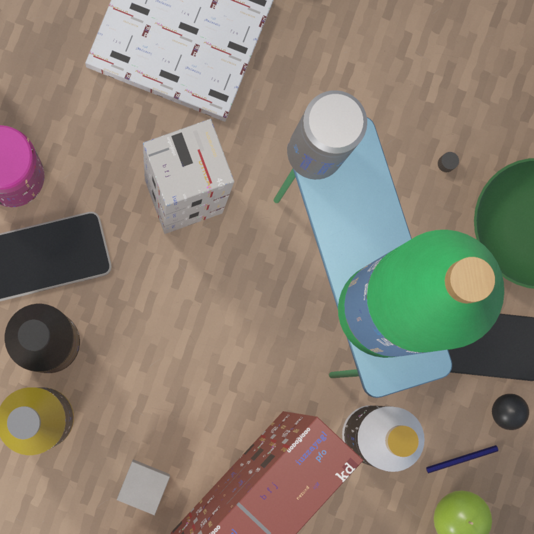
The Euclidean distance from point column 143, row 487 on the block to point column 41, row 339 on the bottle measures 22 centimeters.
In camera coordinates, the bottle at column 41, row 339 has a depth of 117 centimeters.
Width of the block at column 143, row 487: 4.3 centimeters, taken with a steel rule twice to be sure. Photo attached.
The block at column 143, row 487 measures 4.3 centimeters across.
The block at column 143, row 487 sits 129.7 centimeters from the camera.
